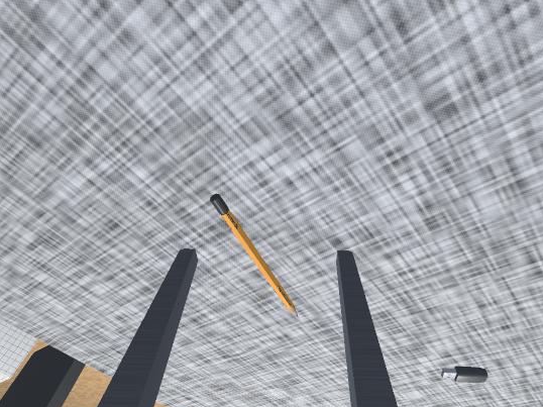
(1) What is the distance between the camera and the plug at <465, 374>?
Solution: About 32.8cm.
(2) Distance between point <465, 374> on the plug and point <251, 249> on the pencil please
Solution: About 24.9cm.
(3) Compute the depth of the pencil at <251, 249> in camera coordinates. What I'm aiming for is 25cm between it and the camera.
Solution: About 26cm.
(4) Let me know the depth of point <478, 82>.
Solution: About 16.8cm.
